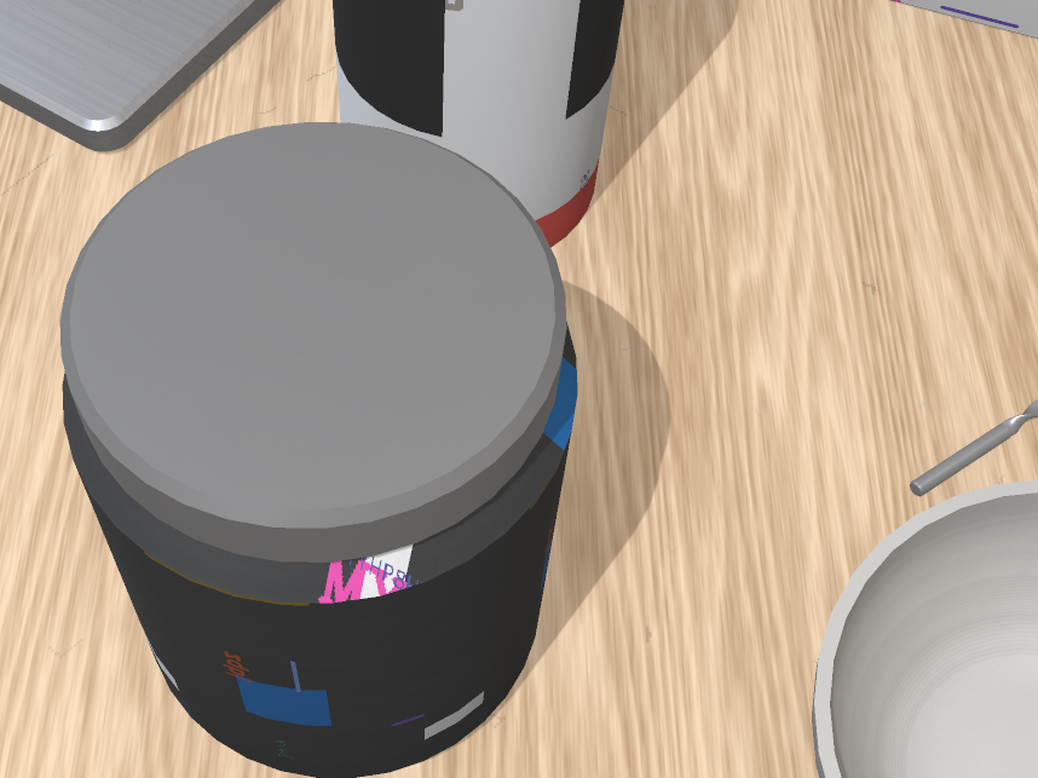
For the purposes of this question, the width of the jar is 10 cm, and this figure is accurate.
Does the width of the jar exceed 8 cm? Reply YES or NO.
YES
